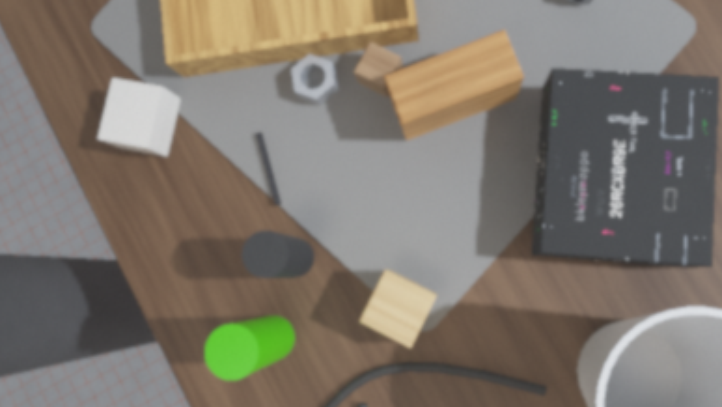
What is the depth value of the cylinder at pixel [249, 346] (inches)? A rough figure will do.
12 inches
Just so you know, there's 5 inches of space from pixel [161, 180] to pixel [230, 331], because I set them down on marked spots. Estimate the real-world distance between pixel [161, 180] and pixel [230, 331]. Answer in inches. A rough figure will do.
5 inches
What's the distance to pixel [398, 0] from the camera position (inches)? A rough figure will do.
14 inches
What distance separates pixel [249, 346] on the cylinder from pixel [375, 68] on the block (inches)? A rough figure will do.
6 inches
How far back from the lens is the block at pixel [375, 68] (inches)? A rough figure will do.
13 inches
